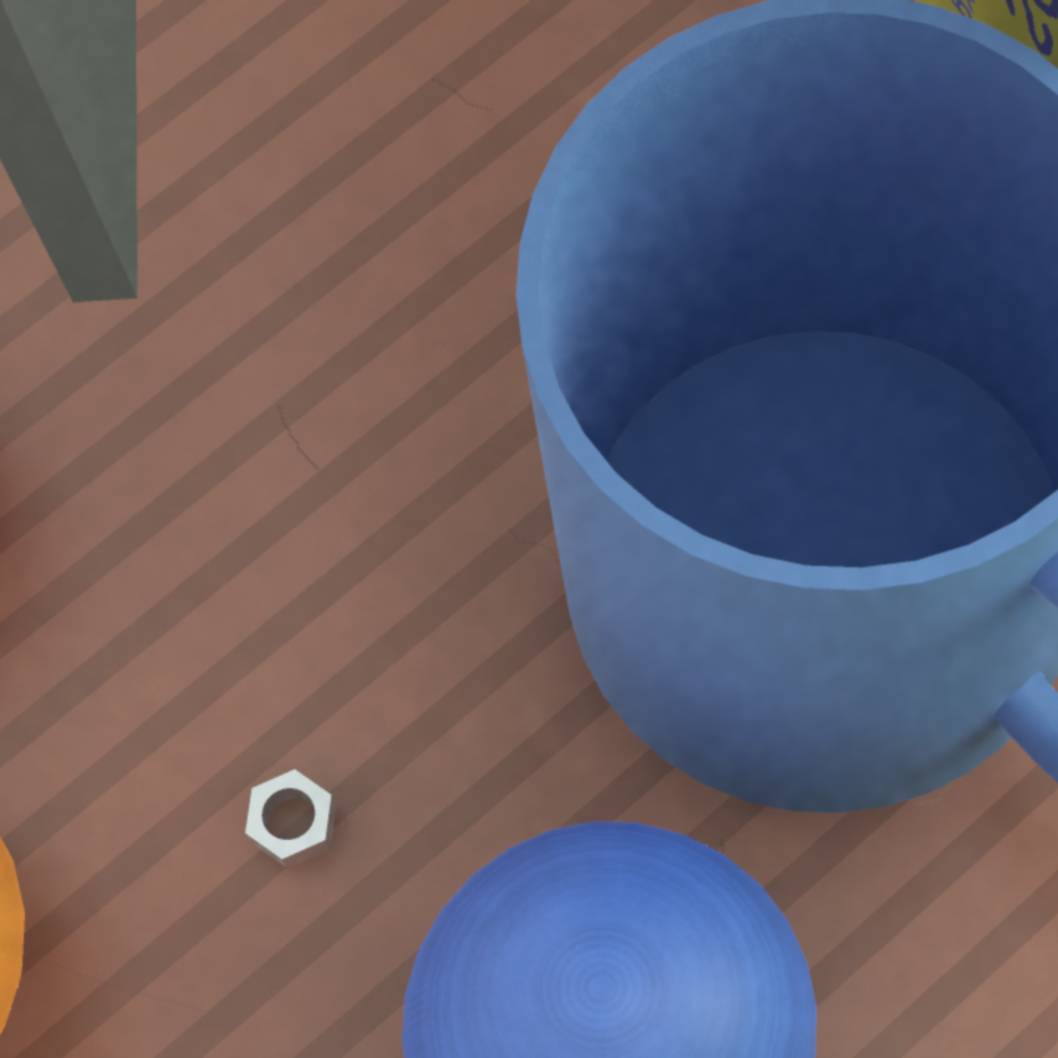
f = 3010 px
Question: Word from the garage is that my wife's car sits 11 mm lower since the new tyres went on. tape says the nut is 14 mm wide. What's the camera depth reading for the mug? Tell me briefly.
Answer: 491 mm.

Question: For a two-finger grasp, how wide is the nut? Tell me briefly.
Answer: 14 mm wide.

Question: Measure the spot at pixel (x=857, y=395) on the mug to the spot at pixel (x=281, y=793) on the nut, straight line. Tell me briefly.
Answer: Straight line: 113 mm.

